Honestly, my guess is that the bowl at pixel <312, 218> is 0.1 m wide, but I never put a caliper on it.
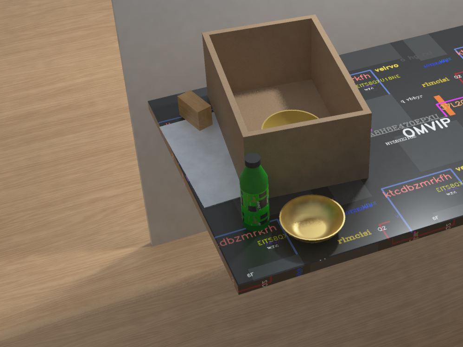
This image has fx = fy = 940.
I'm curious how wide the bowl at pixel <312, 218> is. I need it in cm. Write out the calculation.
Distance ≈ 184.3 cm
Endpoints: (279, 218), (344, 218)
Size in the image = 344 − 279 = 65 px
Physical size = distance × size in the image / focal length = 184.3 × 65 / 940 = 12.7 cm
